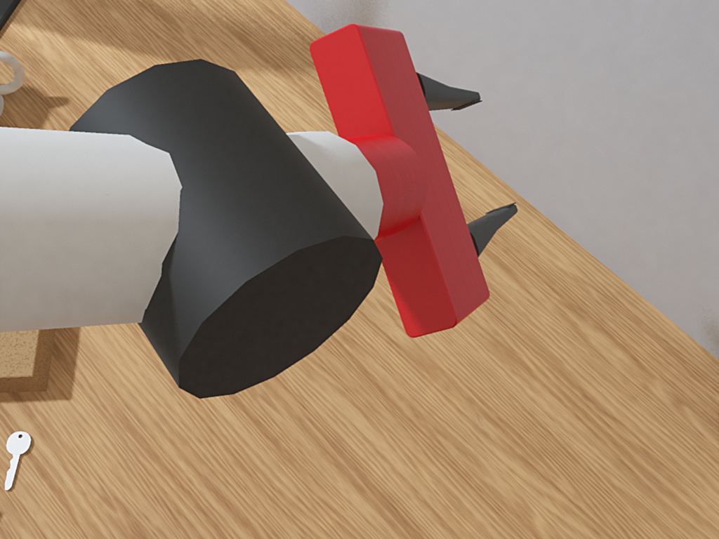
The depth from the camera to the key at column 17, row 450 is 72.8 centimetres.
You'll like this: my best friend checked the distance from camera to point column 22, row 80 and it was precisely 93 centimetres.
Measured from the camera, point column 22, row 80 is 93 centimetres away.
